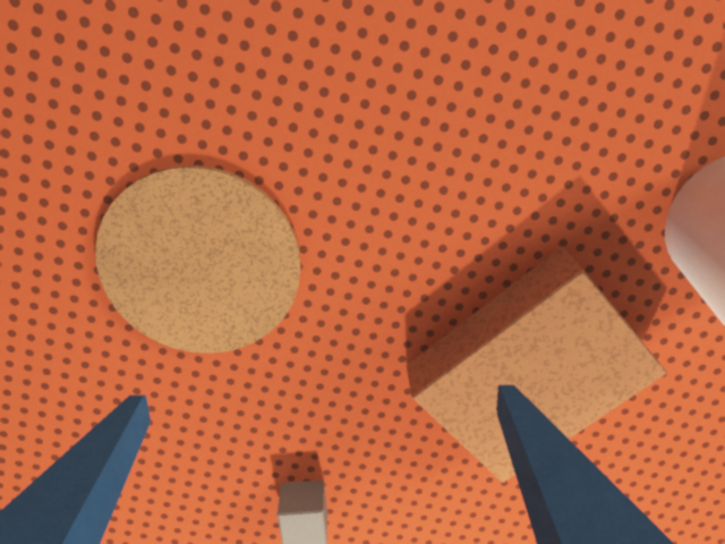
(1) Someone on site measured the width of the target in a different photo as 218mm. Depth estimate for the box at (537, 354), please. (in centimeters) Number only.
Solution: 27.7
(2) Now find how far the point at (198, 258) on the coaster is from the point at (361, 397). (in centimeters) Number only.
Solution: 10.5
